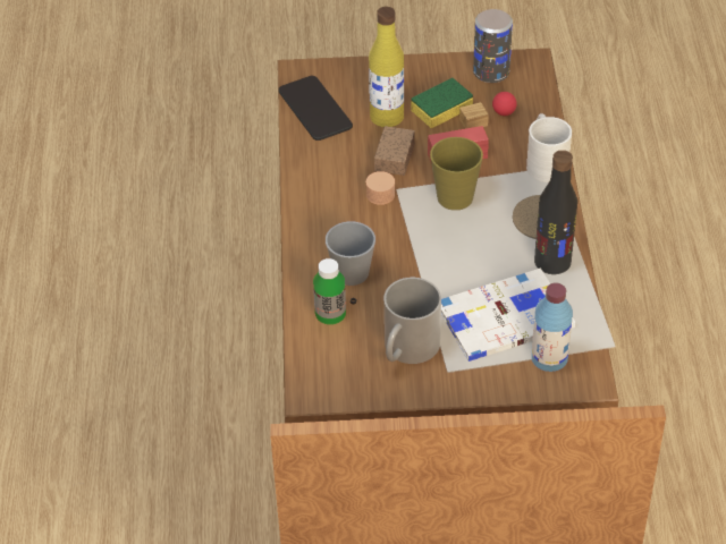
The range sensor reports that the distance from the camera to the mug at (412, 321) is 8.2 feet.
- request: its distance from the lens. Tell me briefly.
The camera is separated from the mug at (412, 321) by 8.2 feet.

